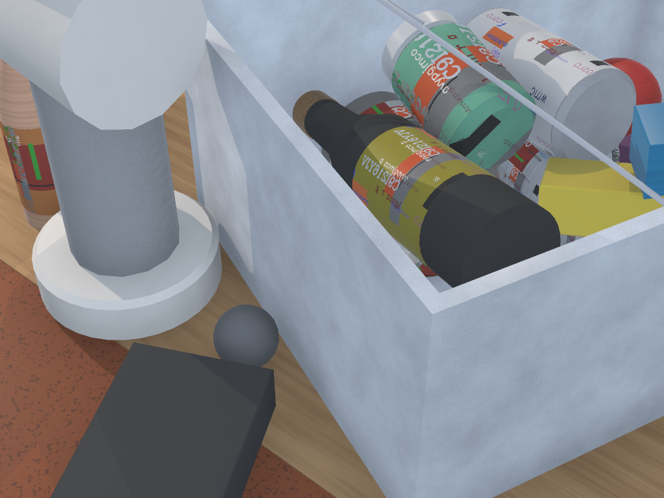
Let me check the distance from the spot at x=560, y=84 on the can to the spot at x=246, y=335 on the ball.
24.2 centimeters.

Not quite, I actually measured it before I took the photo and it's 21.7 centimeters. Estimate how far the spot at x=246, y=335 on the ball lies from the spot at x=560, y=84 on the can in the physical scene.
21.7 centimeters.

